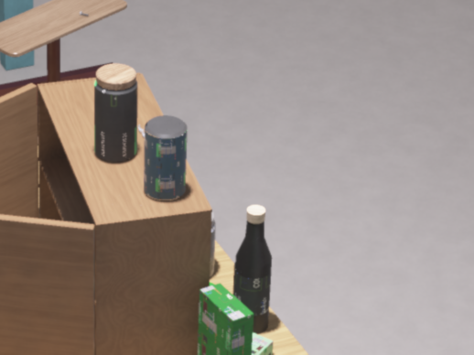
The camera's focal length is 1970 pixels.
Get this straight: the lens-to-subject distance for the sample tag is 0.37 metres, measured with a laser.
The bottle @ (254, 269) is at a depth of 3.23 metres.
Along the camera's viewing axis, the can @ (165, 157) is 3.03 metres out.
